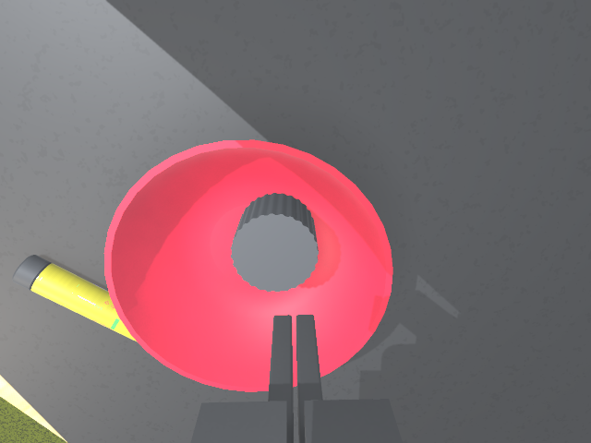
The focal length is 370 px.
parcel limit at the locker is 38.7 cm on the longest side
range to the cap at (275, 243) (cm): 16.8
